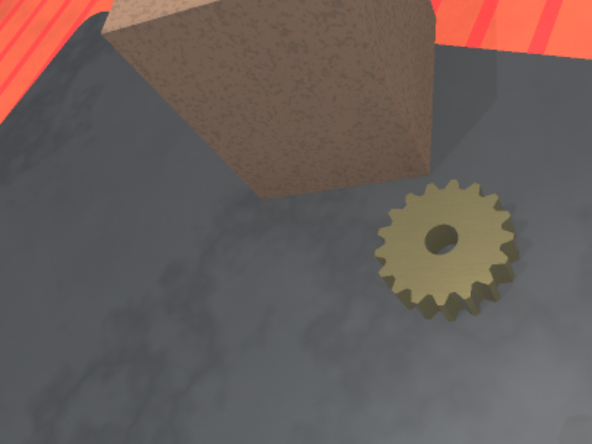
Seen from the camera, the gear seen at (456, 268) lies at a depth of 18.7 centimetres.
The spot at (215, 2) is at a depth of 17.7 centimetres.
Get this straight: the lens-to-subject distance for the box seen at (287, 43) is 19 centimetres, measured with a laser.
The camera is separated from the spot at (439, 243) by 21.3 centimetres.
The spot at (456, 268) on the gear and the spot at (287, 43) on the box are 9.3 centimetres apart.
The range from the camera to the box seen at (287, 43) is 19 centimetres.
